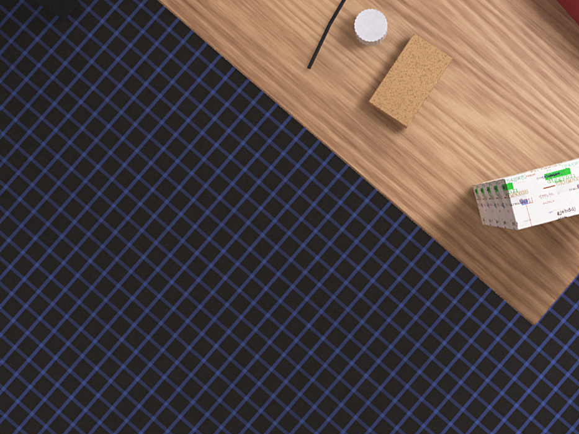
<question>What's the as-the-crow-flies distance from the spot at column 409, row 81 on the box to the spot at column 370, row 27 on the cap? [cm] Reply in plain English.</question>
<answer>Straight line: 9.1 centimetres.</answer>
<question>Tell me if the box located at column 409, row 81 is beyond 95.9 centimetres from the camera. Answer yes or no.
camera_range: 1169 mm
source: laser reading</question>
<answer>Yes.</answer>
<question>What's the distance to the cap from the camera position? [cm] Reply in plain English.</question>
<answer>Depth: 116.7 centimetres.</answer>
